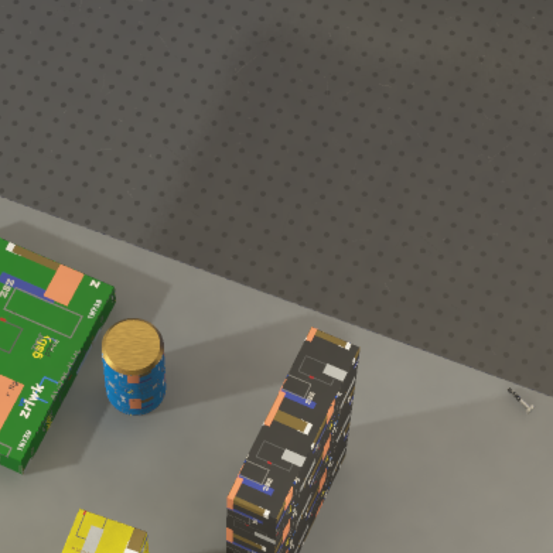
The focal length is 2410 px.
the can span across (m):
0.06
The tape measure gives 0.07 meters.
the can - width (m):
0.07
